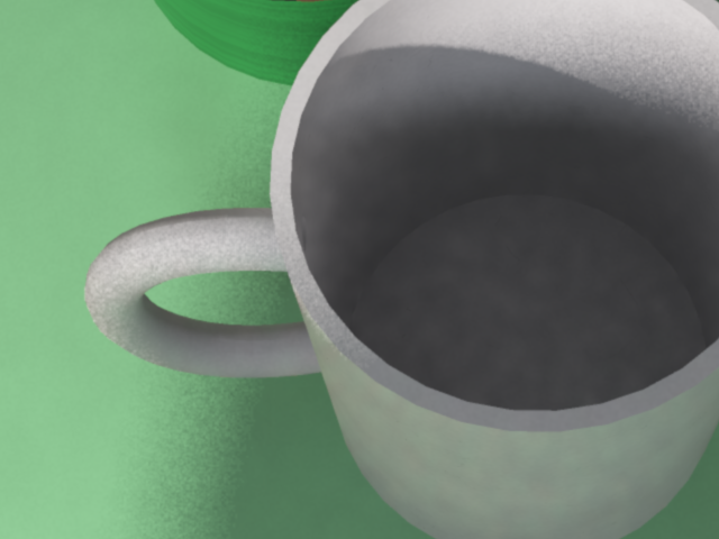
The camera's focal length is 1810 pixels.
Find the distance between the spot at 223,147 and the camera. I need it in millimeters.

380mm

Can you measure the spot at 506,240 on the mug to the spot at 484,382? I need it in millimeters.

30mm

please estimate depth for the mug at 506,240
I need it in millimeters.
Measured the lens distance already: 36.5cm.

365mm

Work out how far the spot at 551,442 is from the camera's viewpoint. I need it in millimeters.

256mm

